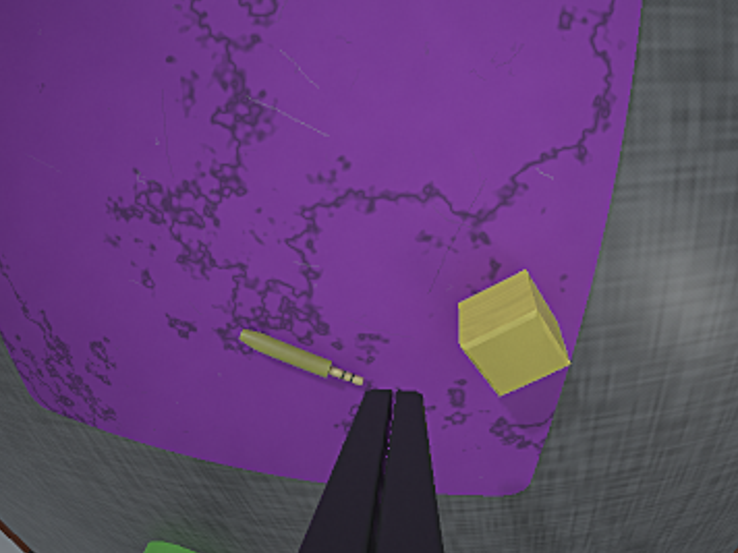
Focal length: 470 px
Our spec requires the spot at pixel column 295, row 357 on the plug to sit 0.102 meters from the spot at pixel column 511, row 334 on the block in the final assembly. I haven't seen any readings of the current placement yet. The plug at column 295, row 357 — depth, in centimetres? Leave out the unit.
17.8
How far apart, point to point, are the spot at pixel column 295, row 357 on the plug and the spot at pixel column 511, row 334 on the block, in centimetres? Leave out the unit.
8.3
